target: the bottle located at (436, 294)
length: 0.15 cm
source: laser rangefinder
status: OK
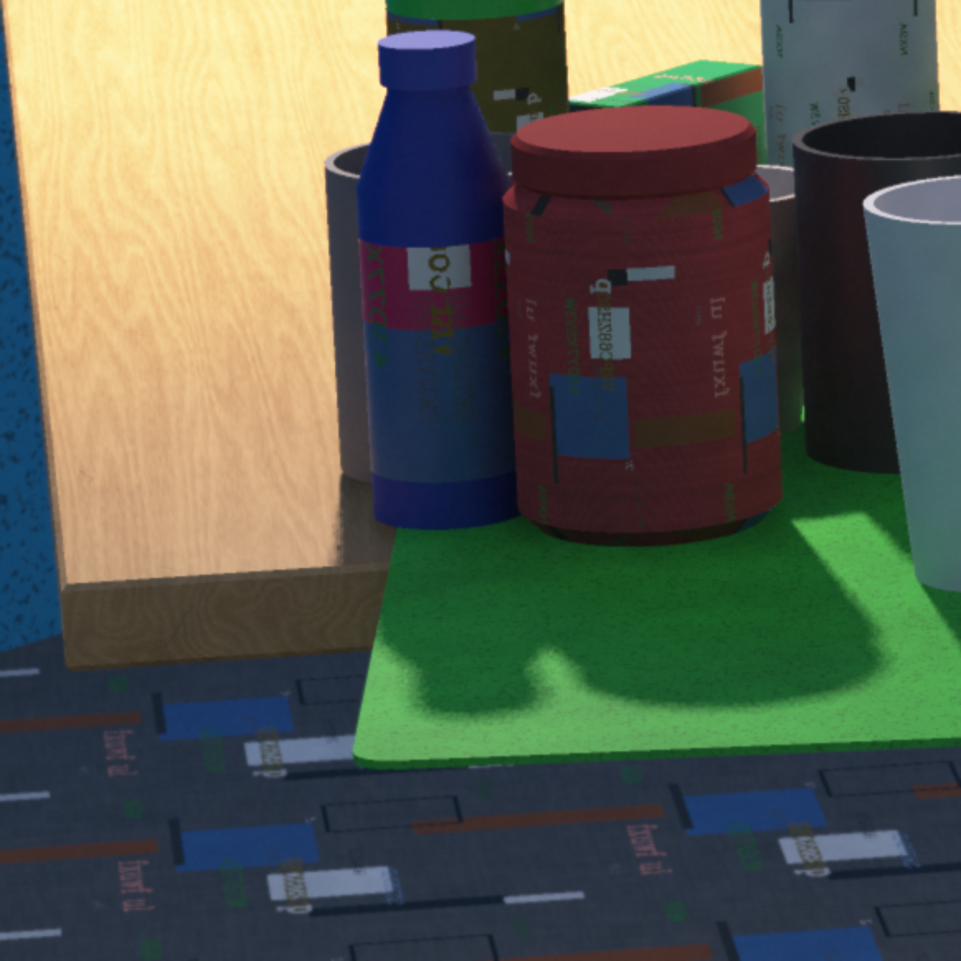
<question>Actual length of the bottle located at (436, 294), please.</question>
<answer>0.15 cm can't be right. It looks like about 0.15 metres.</answer>
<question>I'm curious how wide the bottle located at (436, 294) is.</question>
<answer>0.04 metres</answer>
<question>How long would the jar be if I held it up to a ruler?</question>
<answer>0.14 metres</answer>
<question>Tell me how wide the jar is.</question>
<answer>0.08 metres</answer>
